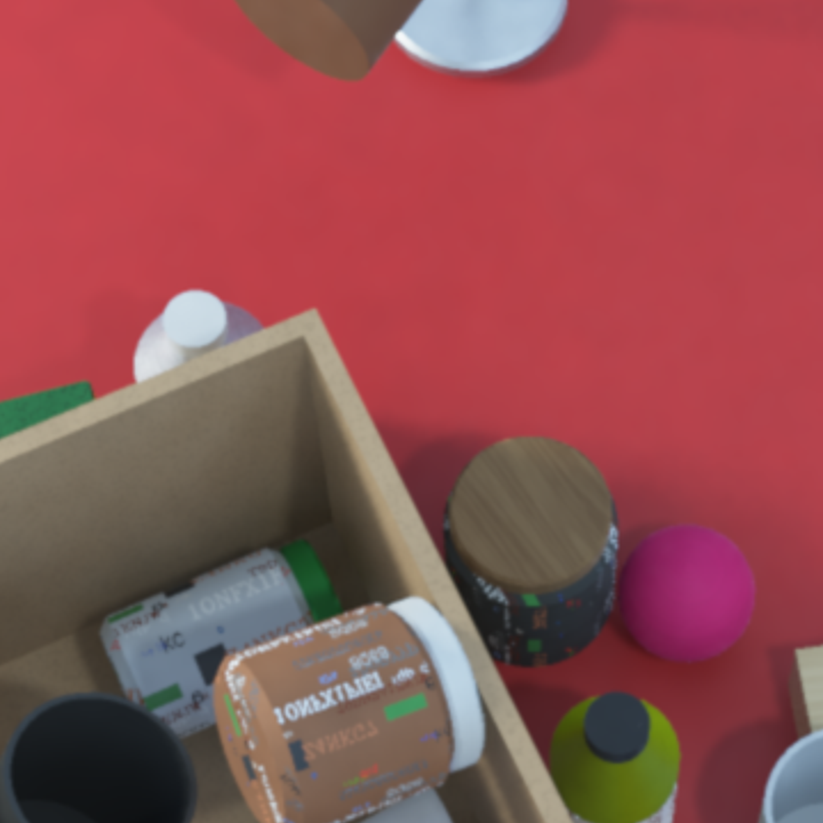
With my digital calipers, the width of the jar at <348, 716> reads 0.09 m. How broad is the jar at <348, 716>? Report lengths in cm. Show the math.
Actual size ≈ 9.0 cm (as stated)
Answer: 9.0 cm
